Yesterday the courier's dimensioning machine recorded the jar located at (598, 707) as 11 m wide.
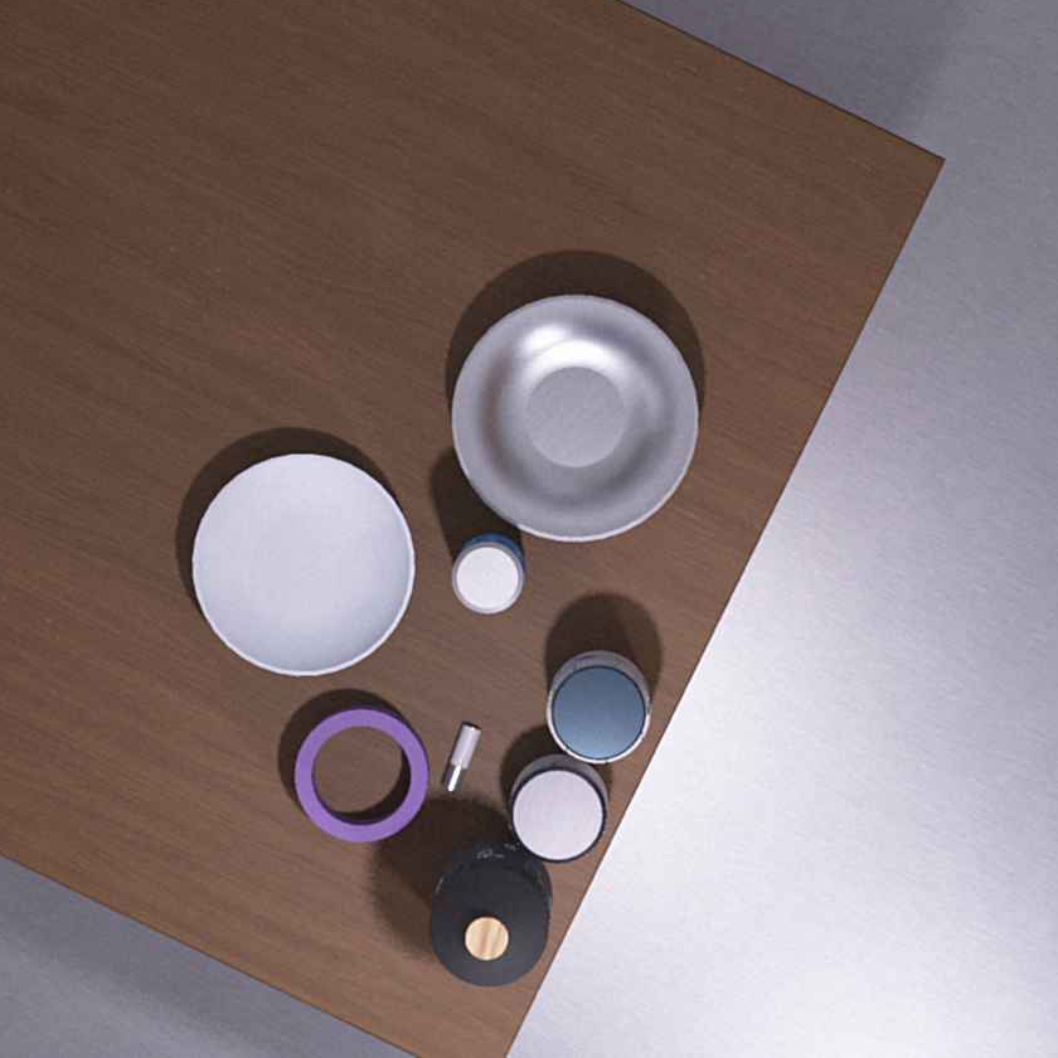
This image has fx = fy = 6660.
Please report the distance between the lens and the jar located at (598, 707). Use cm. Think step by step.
11 m can't be right, so I'll go by the picture.
Actual span: about 7.6 cm
Opposite edges: (547, 707), (649, 707)
Span in the image = 649 - 547 = 102 px
Distance = focal length * actual span / span in the image = 6660 * 7.6 / 102 = 496.2 cm
